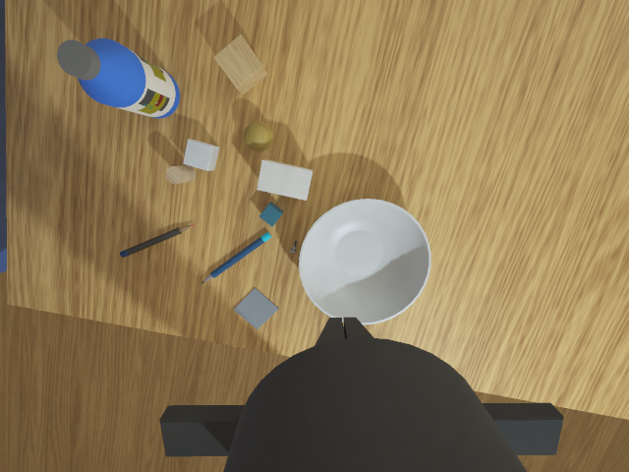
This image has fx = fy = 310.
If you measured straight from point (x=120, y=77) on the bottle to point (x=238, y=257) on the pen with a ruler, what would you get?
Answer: 26.3 centimetres
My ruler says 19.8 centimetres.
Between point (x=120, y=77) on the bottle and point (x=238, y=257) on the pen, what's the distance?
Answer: 19.8 centimetres
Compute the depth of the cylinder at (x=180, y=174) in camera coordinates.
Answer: 31.2 centimetres
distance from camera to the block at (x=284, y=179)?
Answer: 30.4 centimetres
